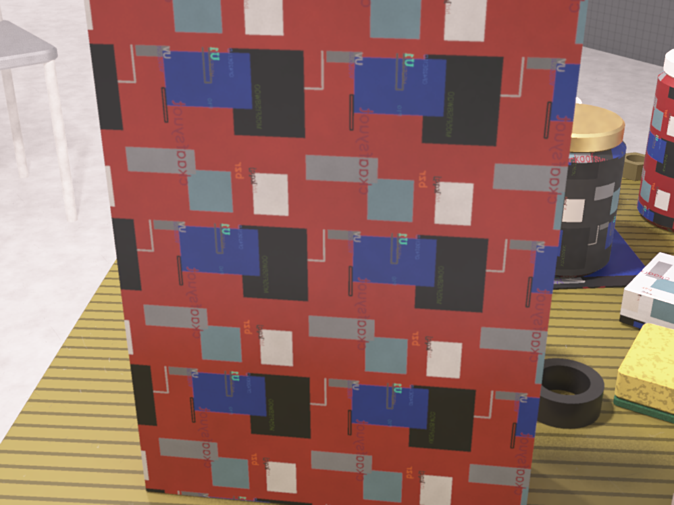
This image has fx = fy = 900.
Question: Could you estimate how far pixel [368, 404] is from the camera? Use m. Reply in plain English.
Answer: Maybe 0.45 m.

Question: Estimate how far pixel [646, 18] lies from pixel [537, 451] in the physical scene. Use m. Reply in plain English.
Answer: Looks like 3.594 m.

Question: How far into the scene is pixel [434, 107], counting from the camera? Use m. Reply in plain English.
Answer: 0.377 m, roughly.

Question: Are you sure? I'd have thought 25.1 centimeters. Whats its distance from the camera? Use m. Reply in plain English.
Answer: Its depth is about 0.377 m.

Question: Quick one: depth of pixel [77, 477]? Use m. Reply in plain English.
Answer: It's about 0.507 m away.

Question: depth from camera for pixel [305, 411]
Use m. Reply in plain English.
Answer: Estimated at 0.457 m.

